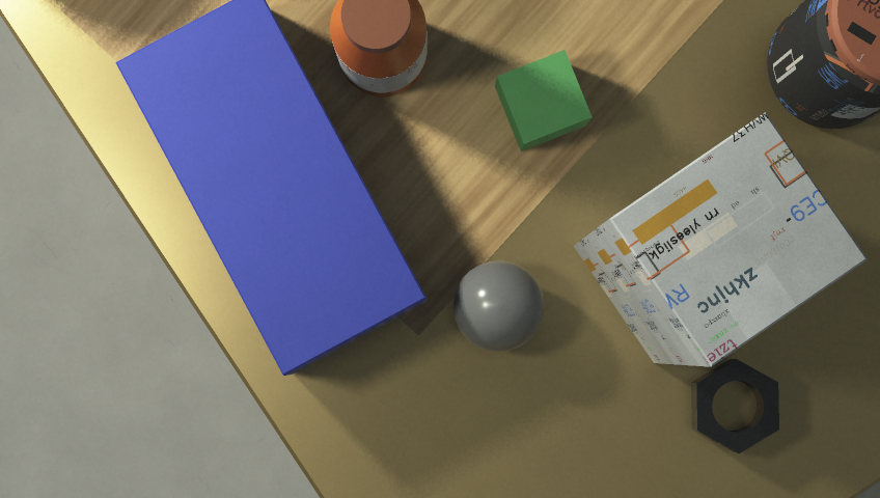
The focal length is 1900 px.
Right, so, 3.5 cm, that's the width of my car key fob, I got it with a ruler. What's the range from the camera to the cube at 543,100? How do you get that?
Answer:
Real size: about 3.6 cm
Edges: (507, 114), (578, 86)
Size in the image = sqrt((578 - 507)^2 + (114 - 86)^2) = 76 px
Depth = focal length * real size / size in the image = 1900 * 3.6 / 76 = 90.0 cm
